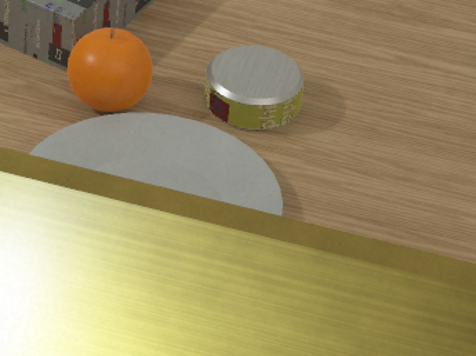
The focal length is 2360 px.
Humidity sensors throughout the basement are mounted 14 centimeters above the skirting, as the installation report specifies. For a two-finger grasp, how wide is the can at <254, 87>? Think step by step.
Distance from the camera ≈ 203.2 cm
Edge pixels: (206, 82), (301, 93)
Apparent size = √((301 - 206)² + (93 - 82)²) = 96 px
Real size = distance from the camera × apparent size / focal length = 203.2 × 96 / 2360 = 8.3 cm
